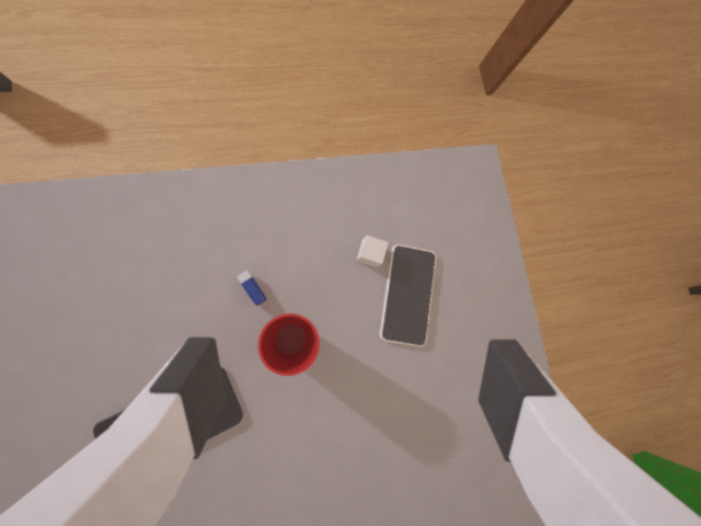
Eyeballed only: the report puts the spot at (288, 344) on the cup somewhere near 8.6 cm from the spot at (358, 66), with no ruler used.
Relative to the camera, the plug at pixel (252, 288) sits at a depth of 44.4 cm.
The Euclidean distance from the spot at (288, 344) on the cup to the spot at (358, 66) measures 136.6 cm.
